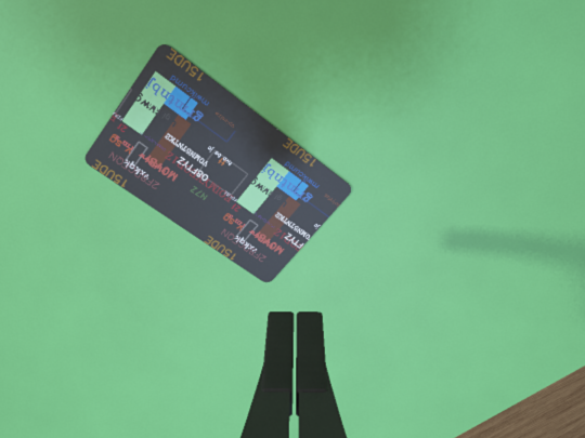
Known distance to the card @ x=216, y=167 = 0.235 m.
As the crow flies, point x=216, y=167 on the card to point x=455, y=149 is 0.106 m.
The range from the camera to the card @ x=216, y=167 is 0.235 m.
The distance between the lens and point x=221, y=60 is 0.217 m.
